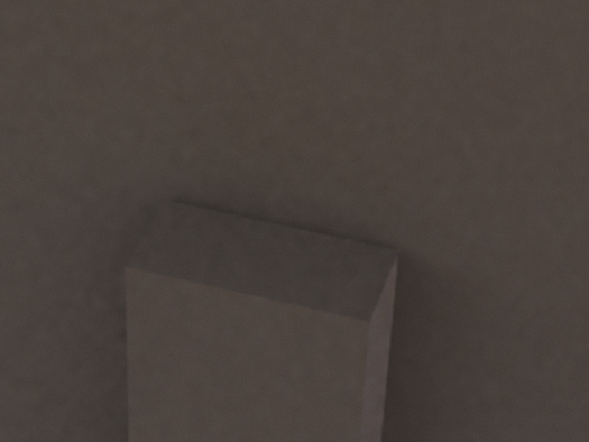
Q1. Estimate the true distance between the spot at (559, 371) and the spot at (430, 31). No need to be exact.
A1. Close to 4 inches.

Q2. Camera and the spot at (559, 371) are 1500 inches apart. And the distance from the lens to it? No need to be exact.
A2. That 1500 inches doesn't fit this picture. I'd estimate 18 inches.

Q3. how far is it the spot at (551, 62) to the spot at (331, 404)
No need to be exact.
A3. Estimated: 4 inches.

